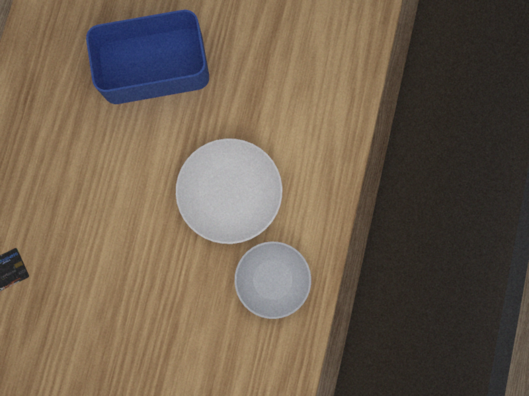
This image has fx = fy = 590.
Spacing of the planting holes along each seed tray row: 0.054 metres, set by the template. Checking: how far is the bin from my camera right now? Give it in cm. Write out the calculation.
True size ≈ 19.1 cm
Endpoints: (91, 67), (203, 47)
Size in pixels = √((203 - 91)² + (67 - 47)²) = 114 px
Distance from the camera = focal length · true size / size in pixels = 590 · 19.1 / 114 = 98.9 cm
